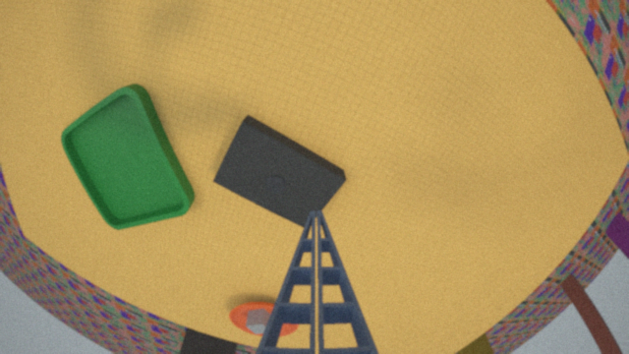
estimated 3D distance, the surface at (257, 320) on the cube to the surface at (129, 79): 401 mm
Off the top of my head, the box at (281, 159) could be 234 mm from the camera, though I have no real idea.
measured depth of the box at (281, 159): 242 mm
